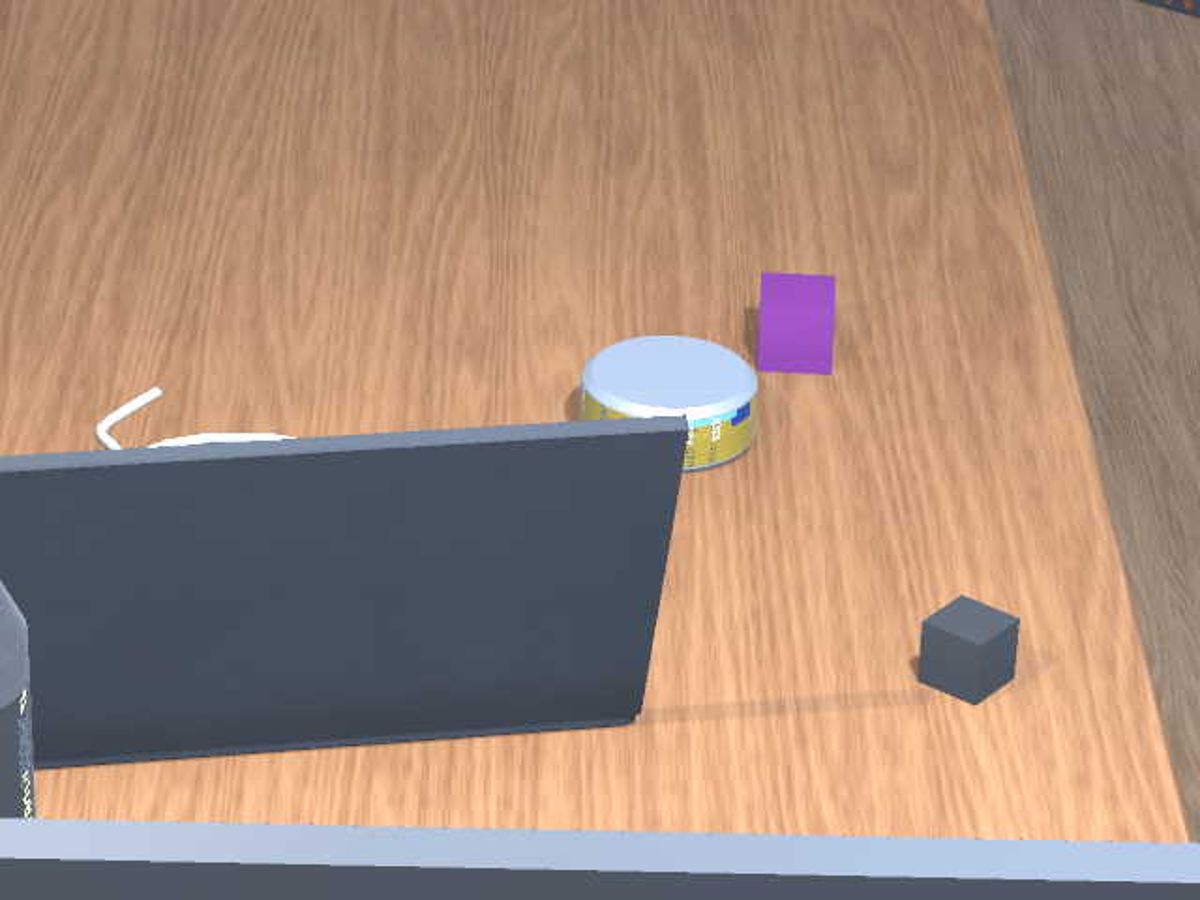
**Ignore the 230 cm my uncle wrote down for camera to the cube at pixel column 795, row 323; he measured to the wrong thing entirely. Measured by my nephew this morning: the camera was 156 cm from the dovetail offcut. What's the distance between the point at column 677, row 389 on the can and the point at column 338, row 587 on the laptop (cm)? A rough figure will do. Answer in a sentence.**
Taking depth into account, the point at column 677, row 389 on the can and the point at column 338, row 587 on the laptop are 35 cm apart.

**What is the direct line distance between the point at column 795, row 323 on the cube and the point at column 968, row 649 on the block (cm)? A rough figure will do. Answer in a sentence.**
The Euclidean distance from the point at column 795, row 323 on the cube to the point at column 968, row 649 on the block measures 31 cm.

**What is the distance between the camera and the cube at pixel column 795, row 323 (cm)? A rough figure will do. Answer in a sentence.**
The camera is separated from the cube at pixel column 795, row 323 by 203 cm.

